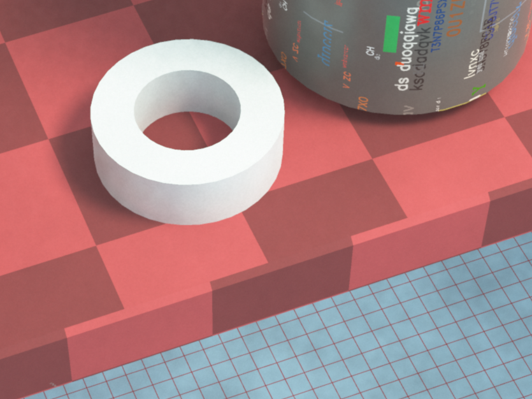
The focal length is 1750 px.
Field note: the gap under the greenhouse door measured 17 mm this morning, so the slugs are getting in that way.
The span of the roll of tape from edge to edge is 56 mm.
